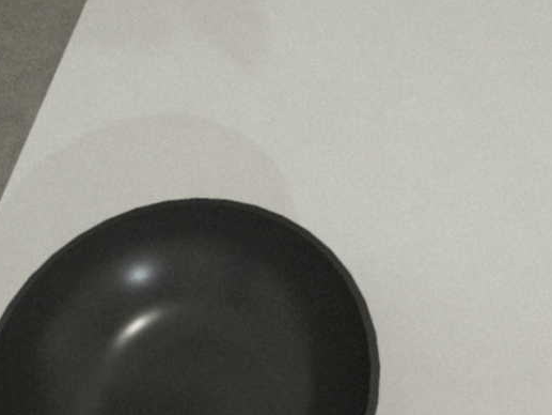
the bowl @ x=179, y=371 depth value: 10.3 inches
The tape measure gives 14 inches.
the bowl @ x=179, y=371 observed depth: 14 inches
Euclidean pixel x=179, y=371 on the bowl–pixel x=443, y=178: 7.5 inches
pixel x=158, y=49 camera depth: 19.9 inches
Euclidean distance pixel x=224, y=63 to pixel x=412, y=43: 5.2 inches
